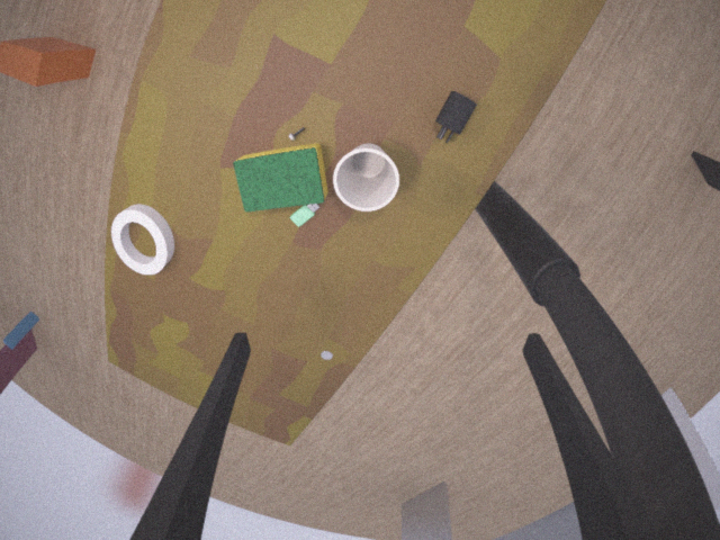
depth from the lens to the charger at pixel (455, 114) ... 33.8cm
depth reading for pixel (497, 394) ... 189.9cm
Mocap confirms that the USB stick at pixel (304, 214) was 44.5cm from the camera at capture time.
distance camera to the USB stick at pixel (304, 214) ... 44.5cm
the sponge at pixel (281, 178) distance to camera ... 39.1cm
